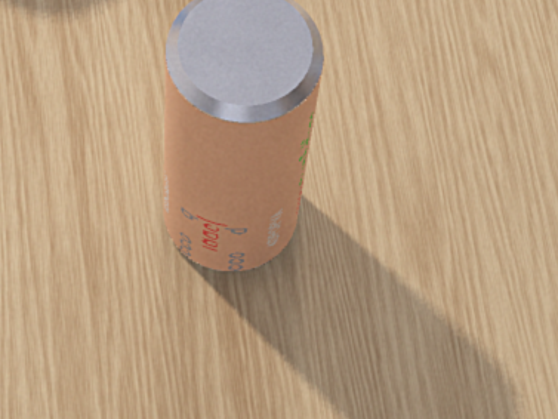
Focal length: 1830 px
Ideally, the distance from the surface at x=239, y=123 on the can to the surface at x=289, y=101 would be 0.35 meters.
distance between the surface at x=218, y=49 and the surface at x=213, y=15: 0.013 meters
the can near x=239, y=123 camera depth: 0.6 meters
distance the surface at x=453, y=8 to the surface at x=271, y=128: 0.194 meters
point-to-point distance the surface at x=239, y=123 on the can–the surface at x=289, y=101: 0.018 meters
